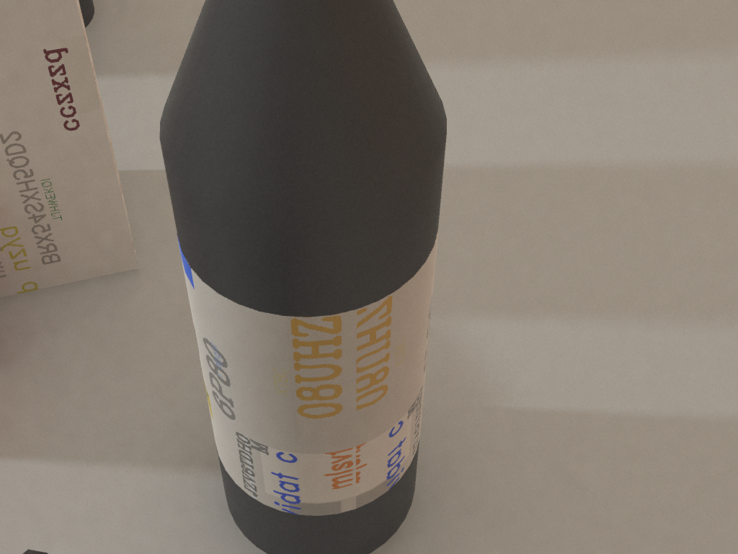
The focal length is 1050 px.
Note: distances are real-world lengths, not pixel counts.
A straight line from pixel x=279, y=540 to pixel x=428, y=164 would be 178 millimetres long.
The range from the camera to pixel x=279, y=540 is 383 millimetres.
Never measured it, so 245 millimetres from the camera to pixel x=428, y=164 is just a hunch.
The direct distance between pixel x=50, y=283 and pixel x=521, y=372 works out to 217 millimetres.
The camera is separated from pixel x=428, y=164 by 265 millimetres.
